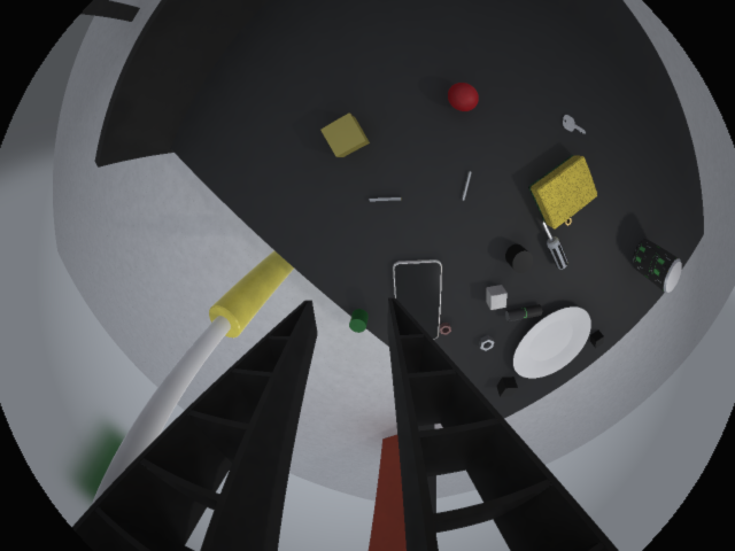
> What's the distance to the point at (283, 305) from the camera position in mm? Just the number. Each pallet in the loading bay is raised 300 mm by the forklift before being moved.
1311
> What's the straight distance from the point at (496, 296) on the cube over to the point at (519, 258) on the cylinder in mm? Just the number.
71
